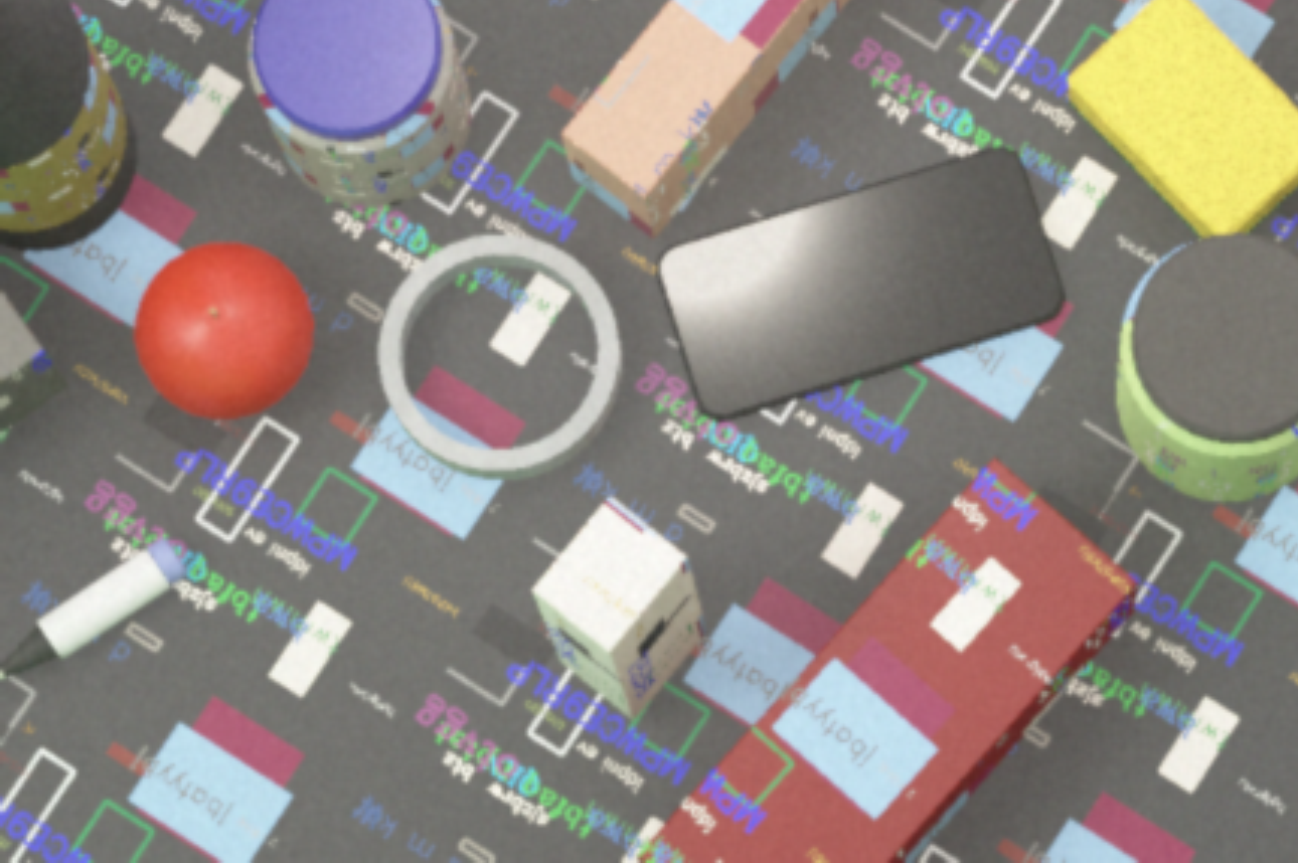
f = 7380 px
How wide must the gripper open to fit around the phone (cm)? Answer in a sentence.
In reality, the phone is 7 centimeters wide.
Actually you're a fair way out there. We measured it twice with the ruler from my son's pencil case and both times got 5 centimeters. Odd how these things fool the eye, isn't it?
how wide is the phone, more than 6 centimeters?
no
